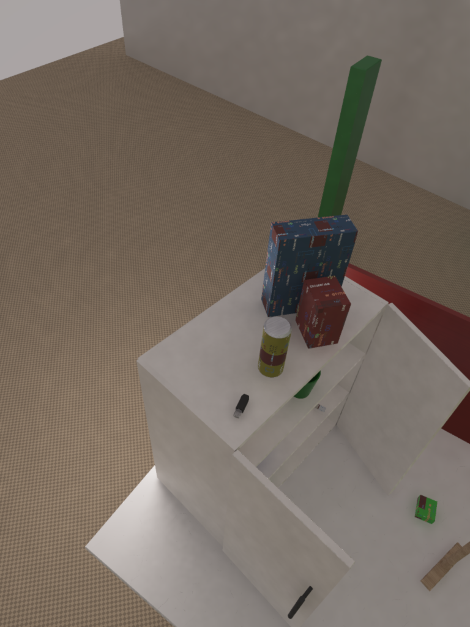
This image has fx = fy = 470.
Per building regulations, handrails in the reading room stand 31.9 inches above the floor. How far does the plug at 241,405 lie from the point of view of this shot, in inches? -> 34.8 inches
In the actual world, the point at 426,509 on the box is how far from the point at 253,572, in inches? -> 21.4 inches
